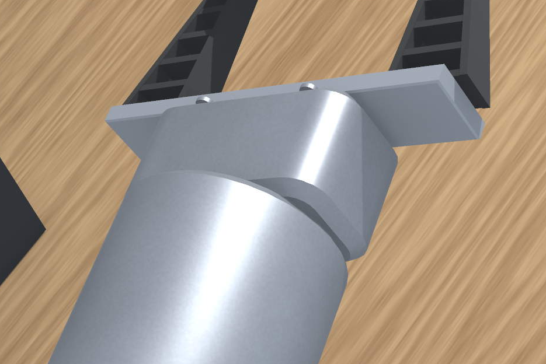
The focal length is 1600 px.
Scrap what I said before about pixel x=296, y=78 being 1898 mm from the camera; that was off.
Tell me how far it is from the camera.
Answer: 1578 mm
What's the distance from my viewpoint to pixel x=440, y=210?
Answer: 1509 mm
